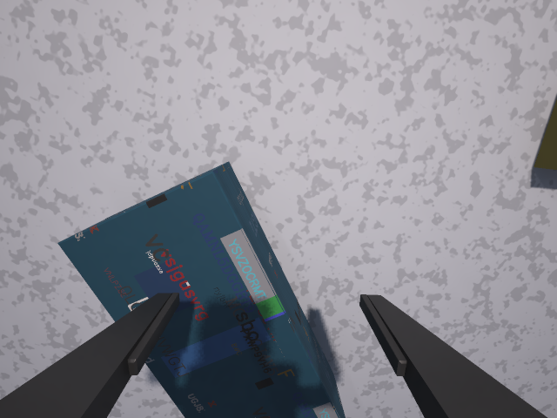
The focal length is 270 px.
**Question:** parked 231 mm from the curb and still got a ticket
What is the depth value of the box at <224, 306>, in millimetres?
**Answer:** 136

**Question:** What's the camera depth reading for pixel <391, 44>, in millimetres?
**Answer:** 150

